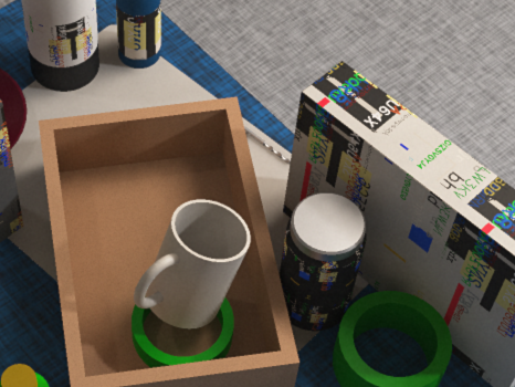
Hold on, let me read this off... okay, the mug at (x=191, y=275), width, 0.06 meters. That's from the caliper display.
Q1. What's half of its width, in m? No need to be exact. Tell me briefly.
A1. That would be 0.03 meters.

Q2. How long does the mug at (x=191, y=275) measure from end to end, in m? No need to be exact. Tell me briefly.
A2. The overall length of the mug at (x=191, y=275) works out to 0.1 meters.

